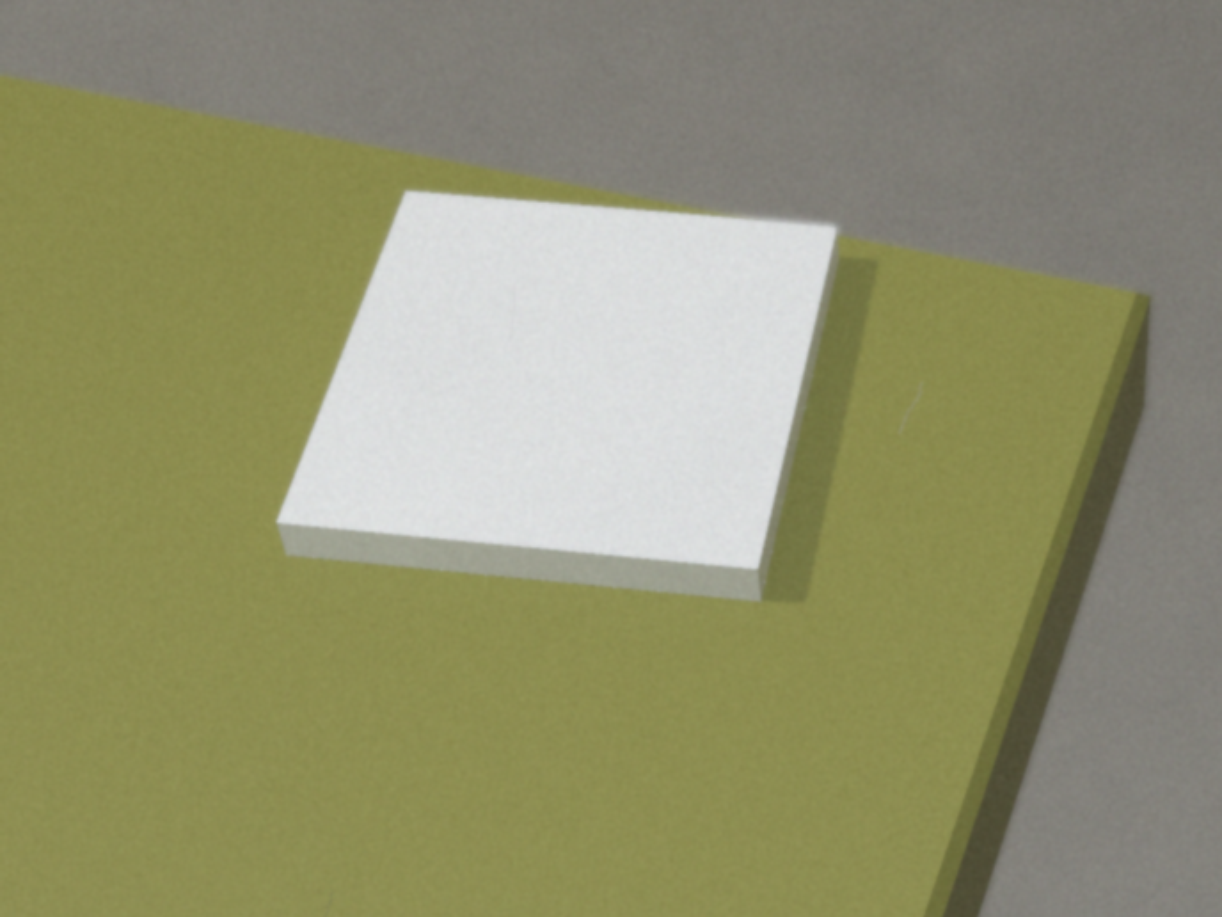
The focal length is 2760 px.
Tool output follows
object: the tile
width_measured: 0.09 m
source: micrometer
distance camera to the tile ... 0.52 m
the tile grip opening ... 0.09 m
